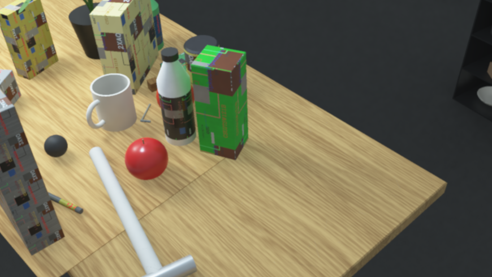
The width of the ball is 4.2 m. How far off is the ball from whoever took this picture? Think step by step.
4.2 m can't be right, so I'll go by the picture.
Real span ≈ 4.2 cm
Edge pixels: (43, 146), (67, 146)
Span in the image = 67 − 43 = 24 px
Focal length ≈ 510 px
Distance from the camera = focal length × real span ÷ span in the image = 510 × 4.2 ÷ 24 = 89.2 cm
